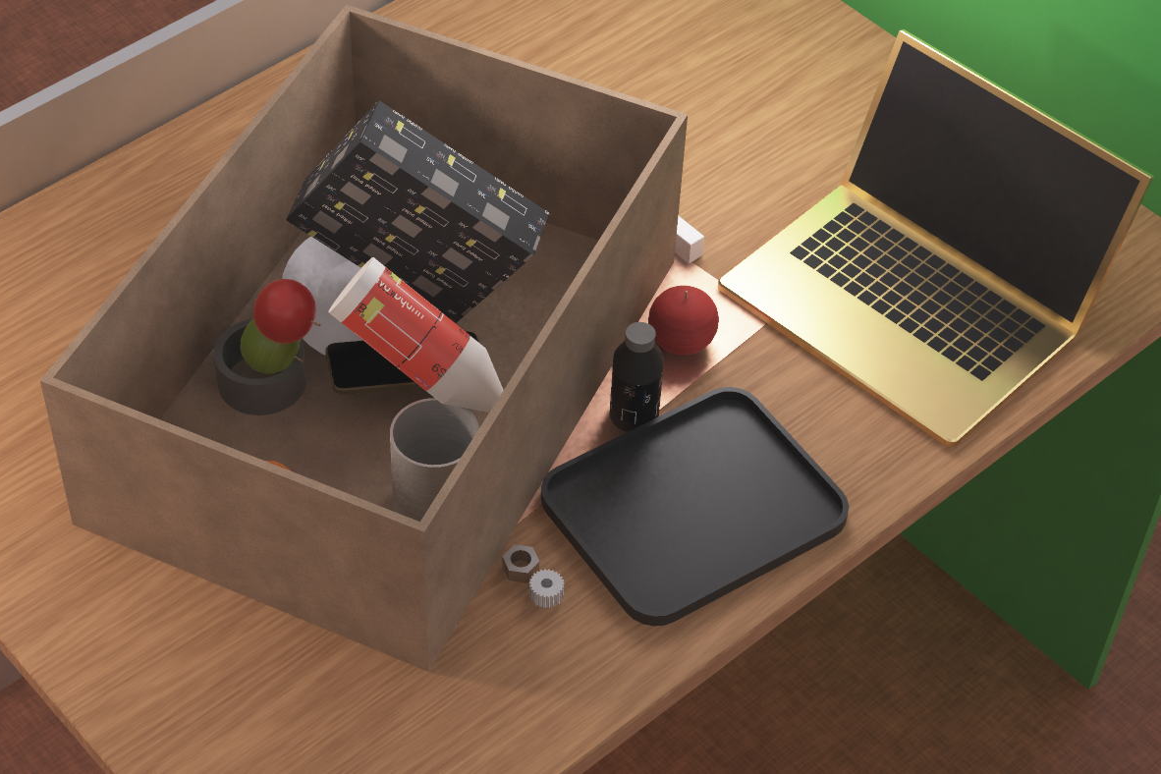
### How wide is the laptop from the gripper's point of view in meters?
0.32 meters

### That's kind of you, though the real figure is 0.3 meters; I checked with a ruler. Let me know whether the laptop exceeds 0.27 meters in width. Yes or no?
yes

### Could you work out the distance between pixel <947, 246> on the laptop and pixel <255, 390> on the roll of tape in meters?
0.73 meters

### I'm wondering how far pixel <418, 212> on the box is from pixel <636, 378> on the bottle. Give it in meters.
0.26 meters

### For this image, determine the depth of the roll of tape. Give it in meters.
2.16 meters

